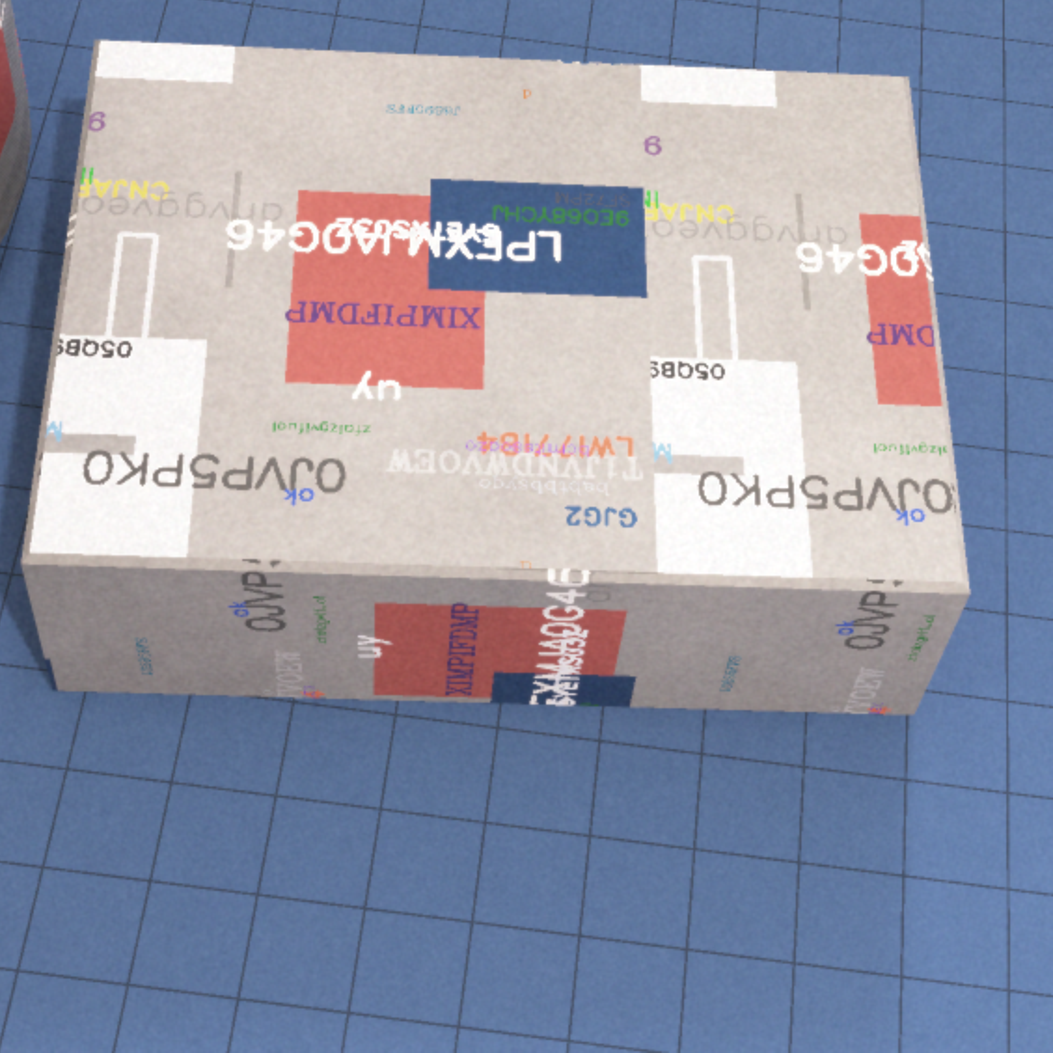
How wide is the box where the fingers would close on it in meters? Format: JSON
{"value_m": 0.087}
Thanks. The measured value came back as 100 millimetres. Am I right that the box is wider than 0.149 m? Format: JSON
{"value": false}
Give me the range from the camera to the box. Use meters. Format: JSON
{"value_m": 0.252}
